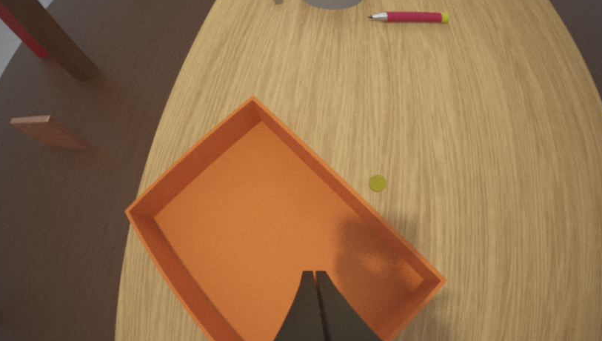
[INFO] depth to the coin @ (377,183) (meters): 0.276
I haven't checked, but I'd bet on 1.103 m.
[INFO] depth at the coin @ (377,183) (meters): 0.276
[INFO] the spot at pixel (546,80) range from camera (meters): 0.307
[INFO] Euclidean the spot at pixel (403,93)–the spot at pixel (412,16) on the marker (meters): 0.144
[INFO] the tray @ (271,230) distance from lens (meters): 0.268
